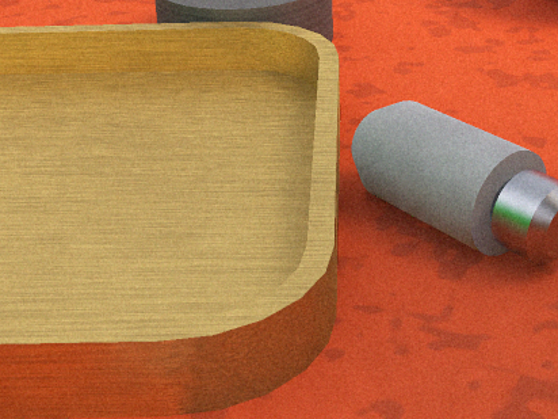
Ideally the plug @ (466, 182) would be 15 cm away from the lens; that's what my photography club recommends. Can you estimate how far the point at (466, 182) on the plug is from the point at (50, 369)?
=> The segment joining the point at (466, 182) on the plug and the point at (50, 369) has a length of 8.6 cm.
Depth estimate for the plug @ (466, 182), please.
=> The distance from the camera to the plug @ (466, 182) is 20.7 cm.
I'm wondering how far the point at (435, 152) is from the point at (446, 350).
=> Taking depth into account, the point at (446, 350) and the point at (435, 152) are 4.4 cm apart.
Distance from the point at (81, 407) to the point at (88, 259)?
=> A straight line from the point at (88, 259) to the point at (81, 407) would be 4.5 cm long.
